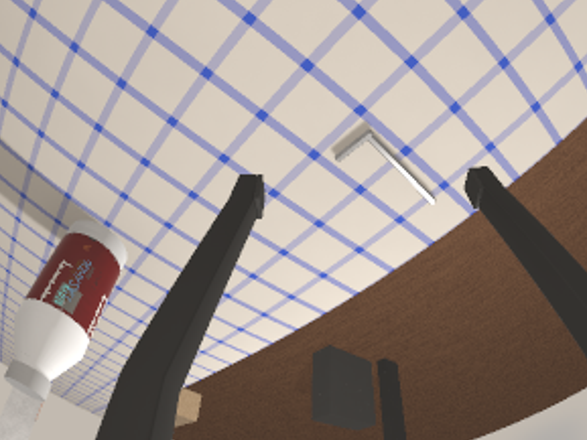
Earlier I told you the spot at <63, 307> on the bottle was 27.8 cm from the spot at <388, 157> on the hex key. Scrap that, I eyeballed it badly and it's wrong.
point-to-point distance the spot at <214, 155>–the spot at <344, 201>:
8.4 cm
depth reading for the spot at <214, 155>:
21.2 cm
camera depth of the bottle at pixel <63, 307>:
20.6 cm
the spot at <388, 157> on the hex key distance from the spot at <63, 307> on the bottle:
22.1 cm
